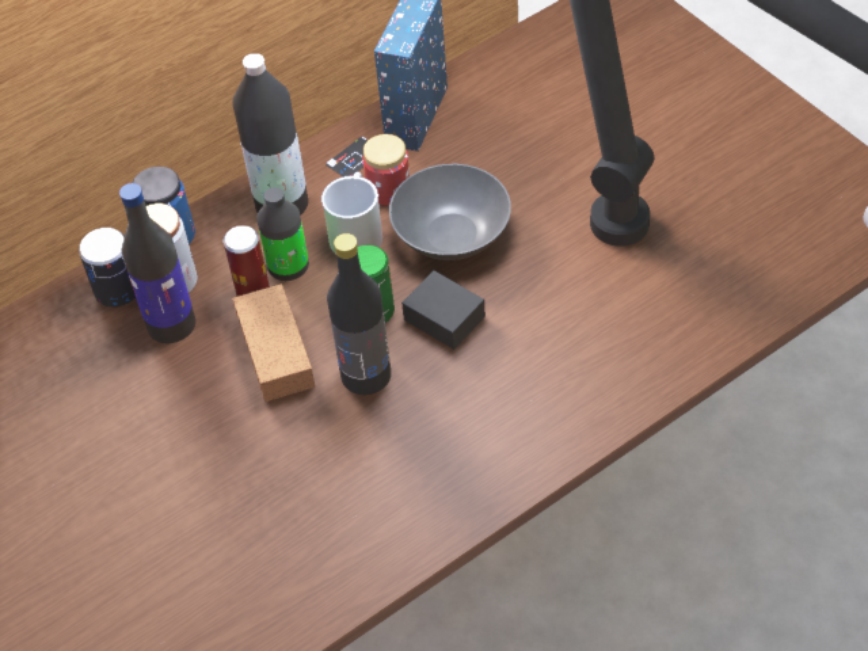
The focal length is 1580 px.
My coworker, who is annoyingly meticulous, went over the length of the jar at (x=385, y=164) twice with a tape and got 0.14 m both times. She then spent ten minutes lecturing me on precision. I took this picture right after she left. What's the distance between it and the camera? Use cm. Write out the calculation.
Physical size = 14.0 cm (given)
Edges: (382, 134), (390, 199)
Size in pixels = sqrt((390 - 382)**2 + (199 - 134)**2) = 65 px
Depth = focal length * physical size / size in pixels = 1580 * 14.0 / 65 = 340.3 cm
